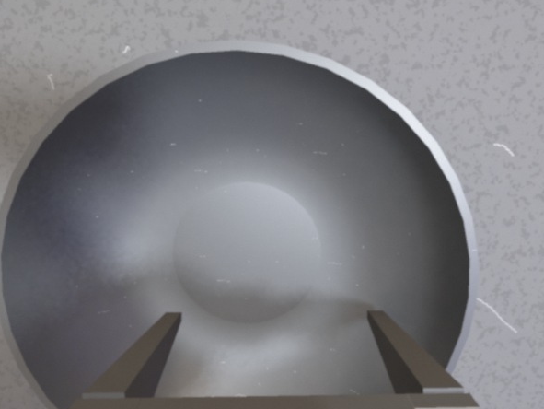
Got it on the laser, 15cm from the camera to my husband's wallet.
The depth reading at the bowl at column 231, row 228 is 16.5cm.
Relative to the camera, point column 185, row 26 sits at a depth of 15cm.
